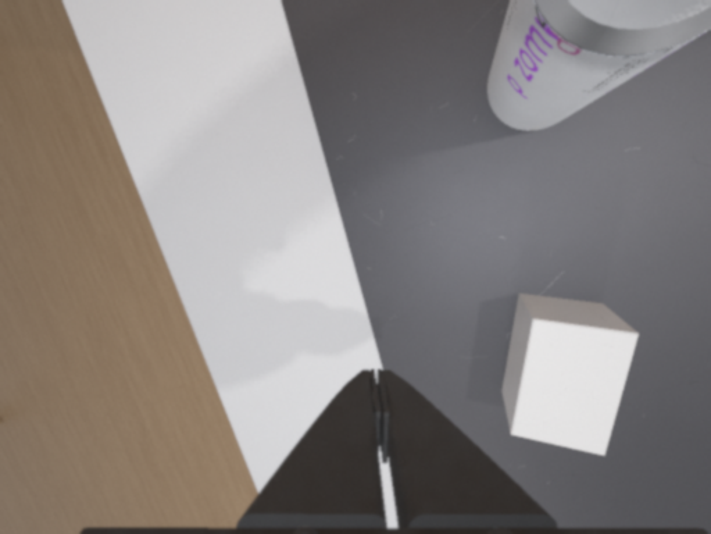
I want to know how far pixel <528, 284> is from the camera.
22.3 cm

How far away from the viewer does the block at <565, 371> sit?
18.4 cm

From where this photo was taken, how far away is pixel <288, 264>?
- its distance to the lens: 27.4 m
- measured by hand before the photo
I think there's been a mix-up: it looks like 27.4 cm, not 27.4 m.

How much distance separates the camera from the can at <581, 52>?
8.6 cm

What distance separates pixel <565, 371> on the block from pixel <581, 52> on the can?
15.9 cm

